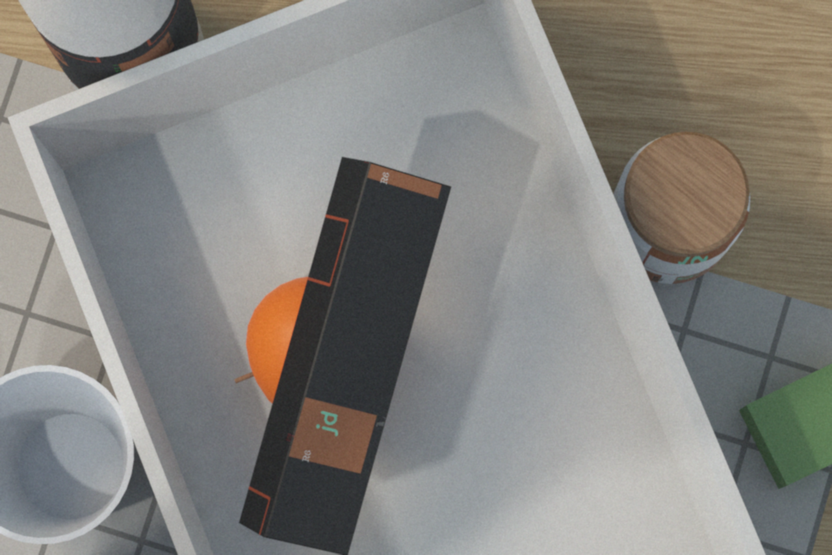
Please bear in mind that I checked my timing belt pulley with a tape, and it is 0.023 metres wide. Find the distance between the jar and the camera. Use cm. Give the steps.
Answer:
Actual size ≈ 6.4 cm
Opposite edges: (627, 229), (747, 178)
Apparent size = √((747 − 627)² + (229 − 178)²) = 130 px
Focal length ≈ 2490 px
Distance from the camera = focal length × actual size / apparent size = 2490 × 6.4 / 130 = 122.6 cm
